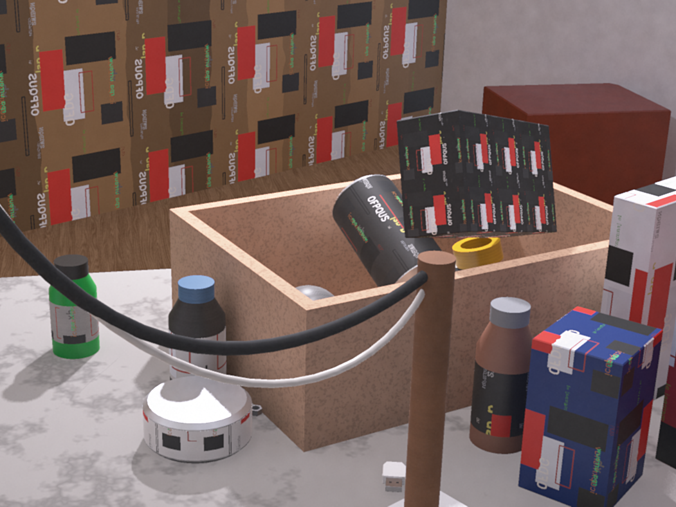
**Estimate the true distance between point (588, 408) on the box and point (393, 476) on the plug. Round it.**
15cm

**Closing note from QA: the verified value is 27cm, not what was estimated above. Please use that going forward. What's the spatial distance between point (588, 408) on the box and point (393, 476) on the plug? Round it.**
27cm

